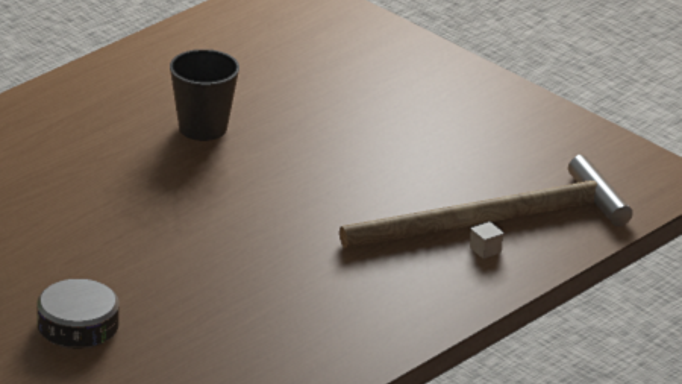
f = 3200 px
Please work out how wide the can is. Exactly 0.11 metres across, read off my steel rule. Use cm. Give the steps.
Physical size ≈ 11.0 cm (your figure)
No estimate is needed, so the answer is 11.0 cm.
